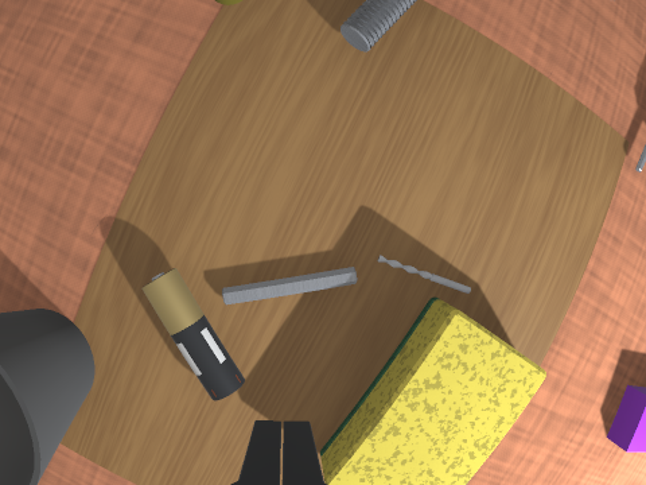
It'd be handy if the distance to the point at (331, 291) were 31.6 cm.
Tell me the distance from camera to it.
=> approx. 23.4 cm
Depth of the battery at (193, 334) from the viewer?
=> approx. 20.8 cm
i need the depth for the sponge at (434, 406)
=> approx. 20.8 cm
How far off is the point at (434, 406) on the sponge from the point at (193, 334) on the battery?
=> approx. 12.6 cm
